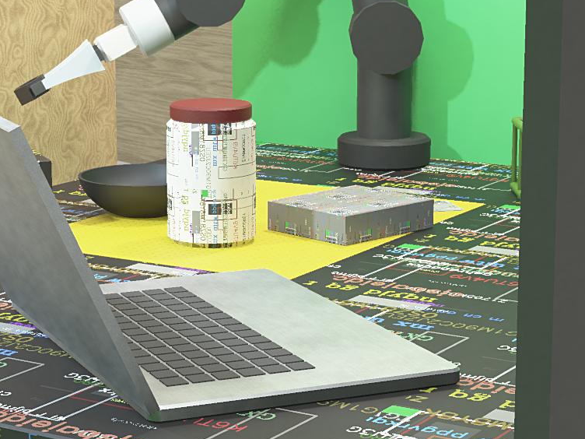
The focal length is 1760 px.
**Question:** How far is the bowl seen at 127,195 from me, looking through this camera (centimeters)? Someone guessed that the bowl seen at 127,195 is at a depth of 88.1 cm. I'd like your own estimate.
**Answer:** 177.9

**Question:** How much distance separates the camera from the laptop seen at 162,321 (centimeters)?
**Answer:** 136.1

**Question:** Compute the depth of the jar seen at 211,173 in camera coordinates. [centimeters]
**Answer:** 165.7

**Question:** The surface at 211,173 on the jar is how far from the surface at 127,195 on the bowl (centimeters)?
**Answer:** 15.3

